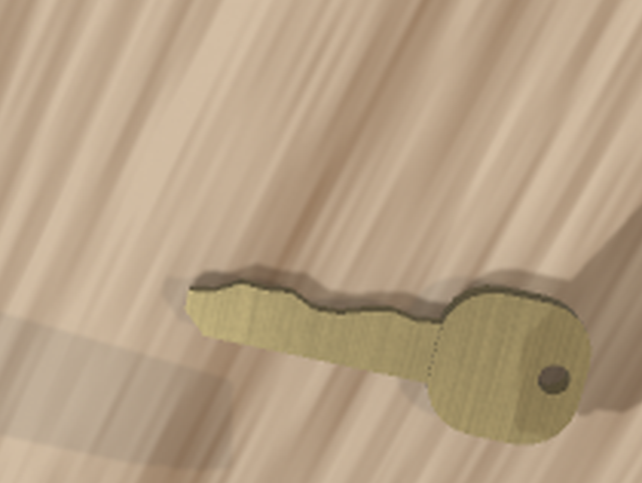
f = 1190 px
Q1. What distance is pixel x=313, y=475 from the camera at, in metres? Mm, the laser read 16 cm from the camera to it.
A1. 0.16 metres

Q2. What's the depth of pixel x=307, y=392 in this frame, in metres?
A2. 0.157 metres

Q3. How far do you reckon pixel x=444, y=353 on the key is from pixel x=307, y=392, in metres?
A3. 0.019 metres

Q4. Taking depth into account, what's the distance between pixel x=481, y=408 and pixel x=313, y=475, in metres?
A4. 0.024 metres

